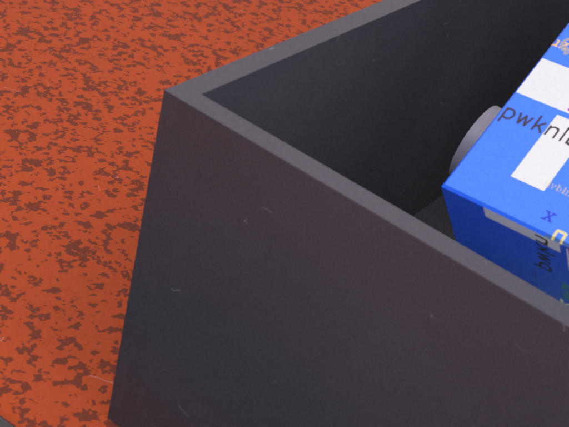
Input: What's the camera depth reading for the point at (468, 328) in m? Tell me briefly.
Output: 0.25m, roughly.
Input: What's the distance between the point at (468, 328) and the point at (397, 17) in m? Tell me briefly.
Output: Estimated: 0.14m.
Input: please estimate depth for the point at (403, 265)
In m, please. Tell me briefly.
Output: Somewhere near 0.25m.
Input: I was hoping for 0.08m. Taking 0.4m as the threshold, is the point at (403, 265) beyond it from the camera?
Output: no
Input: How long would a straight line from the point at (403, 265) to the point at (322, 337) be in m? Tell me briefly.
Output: Just about 0.04m.
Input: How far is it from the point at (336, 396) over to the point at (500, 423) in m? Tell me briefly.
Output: That's roughly 0.05m.
